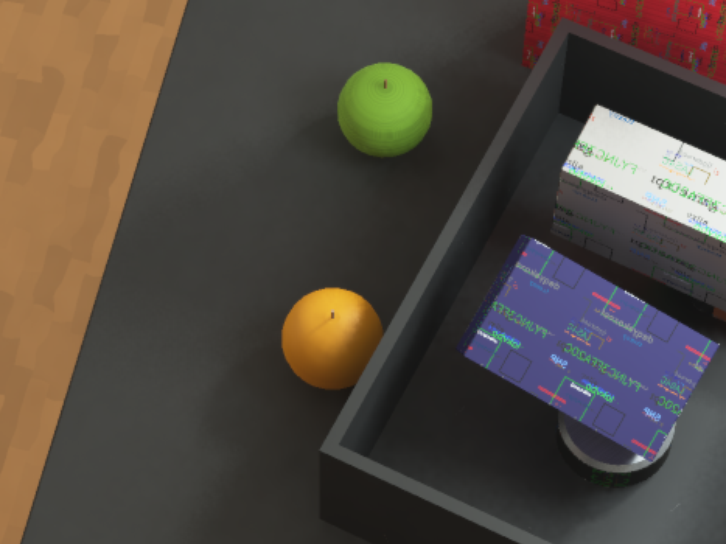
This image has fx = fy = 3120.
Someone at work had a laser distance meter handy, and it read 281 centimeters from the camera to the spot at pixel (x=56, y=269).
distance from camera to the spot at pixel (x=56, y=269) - 281 centimeters
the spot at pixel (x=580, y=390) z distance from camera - 190 centimeters
